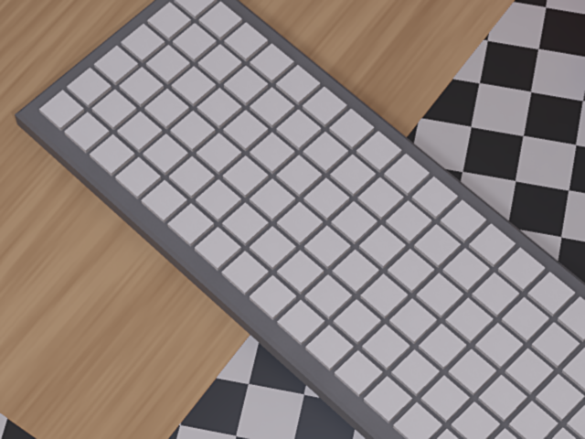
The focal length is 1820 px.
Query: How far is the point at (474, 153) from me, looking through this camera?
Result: Around 934 mm.
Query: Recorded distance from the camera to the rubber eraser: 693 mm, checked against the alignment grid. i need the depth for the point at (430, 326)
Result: Somewhere near 872 mm.
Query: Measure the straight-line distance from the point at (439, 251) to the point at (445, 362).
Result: I'd say 59 mm.
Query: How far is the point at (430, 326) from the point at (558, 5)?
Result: They're about 211 mm apart.
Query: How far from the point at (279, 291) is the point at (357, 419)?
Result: Roughly 75 mm.
